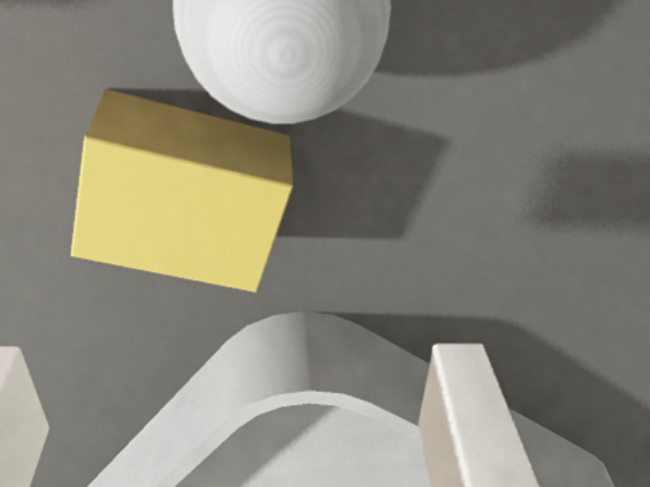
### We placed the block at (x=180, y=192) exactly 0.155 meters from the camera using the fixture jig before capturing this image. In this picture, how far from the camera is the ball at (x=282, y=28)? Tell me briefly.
0.117 meters.

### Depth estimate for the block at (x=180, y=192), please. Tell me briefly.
That's 0.155 meters.

